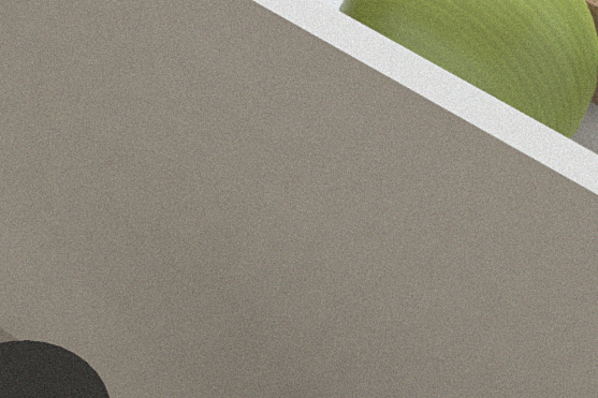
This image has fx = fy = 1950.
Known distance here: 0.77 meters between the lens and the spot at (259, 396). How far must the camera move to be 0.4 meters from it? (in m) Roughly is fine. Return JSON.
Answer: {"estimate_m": 0.37}
